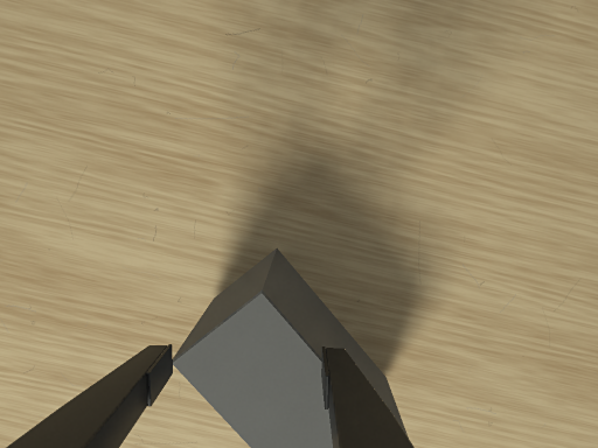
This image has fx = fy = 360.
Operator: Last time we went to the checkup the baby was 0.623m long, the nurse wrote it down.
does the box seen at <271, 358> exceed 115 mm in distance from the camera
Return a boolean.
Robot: true
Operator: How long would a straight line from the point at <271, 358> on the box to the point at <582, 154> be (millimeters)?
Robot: 215 mm
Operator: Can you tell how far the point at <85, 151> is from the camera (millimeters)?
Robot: 223 mm
